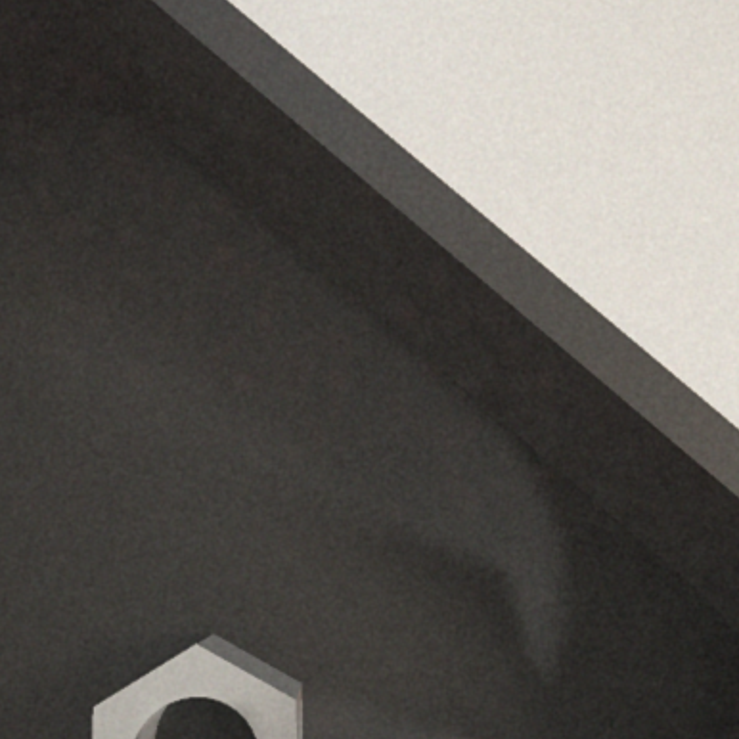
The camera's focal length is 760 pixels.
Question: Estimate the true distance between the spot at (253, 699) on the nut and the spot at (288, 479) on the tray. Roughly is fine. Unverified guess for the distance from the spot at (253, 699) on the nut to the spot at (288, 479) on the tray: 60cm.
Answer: Approximately 3cm.

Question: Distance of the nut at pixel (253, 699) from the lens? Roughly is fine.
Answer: Approximately 9cm.

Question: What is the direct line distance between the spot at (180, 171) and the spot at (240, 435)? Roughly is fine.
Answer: Approximately 4cm.

